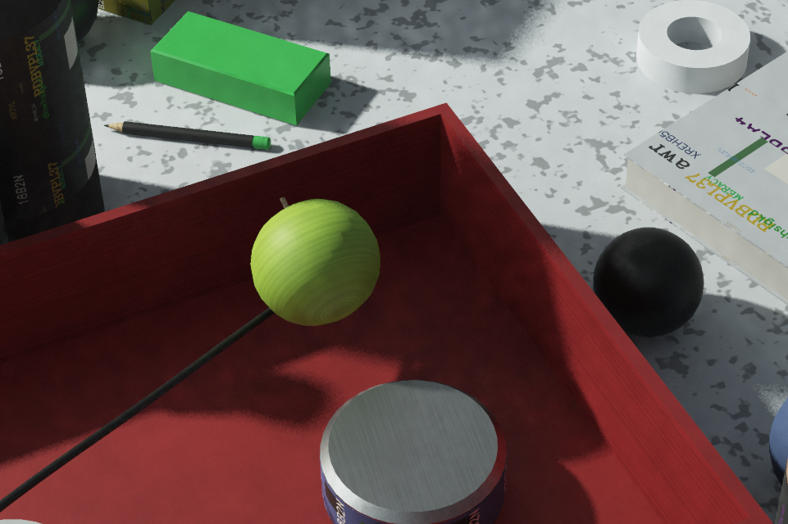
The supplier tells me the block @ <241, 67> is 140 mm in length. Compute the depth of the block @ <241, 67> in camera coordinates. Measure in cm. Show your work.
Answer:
True size = 14.0 cm (from the question)
Edge pixels: (160, 41), (323, 92)
Size in the image = √((323 - 160)² + (92 - 41)²) = 171 px
Focal length ≈ 1880 px
Distance from the camera = focal length · true size / size in the image = 1880 · 14.0 / 171 = 153.9 cm
